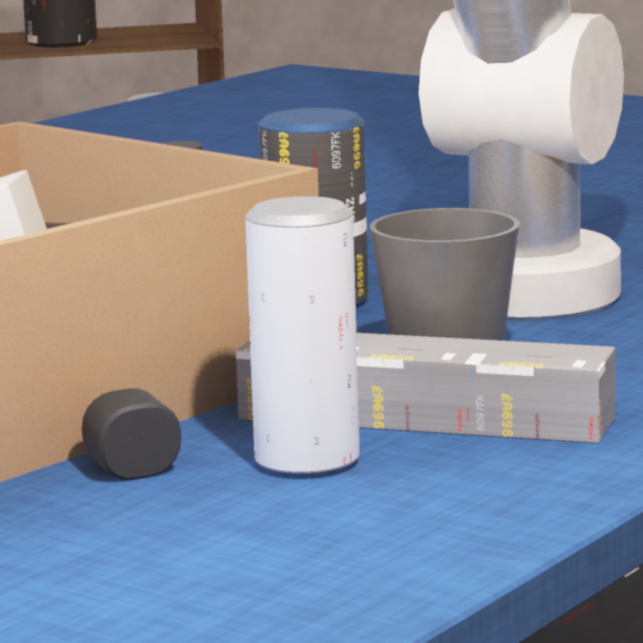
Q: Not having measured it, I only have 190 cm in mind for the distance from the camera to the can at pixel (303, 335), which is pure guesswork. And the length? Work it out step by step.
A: Distance from the camera ~ 116.5 cm
Edge pixels: (298, 196), (306, 477)
Apparent size = sqrt((306 - 298)**2 + (477 - 196)**2) = 281 px
Focal length ~ 2340 px
Physical size = distance from the camera * apparent size / focal length = 116.5 * 281 / 2340 = 14.0 cm
